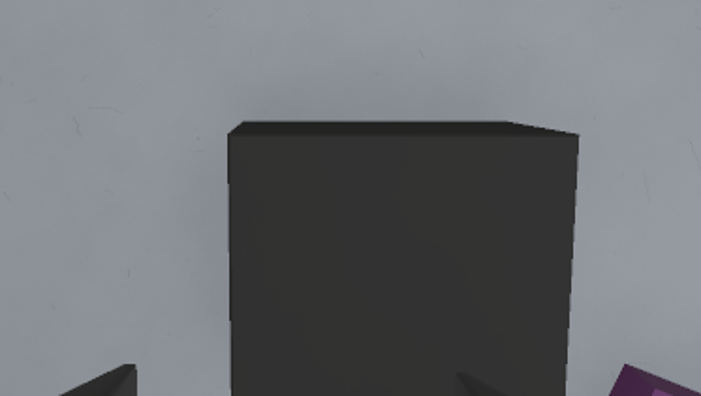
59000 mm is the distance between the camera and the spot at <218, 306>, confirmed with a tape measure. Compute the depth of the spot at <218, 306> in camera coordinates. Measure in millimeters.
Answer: About 270 mm, going by the photo. Is 59000 mm a typo?
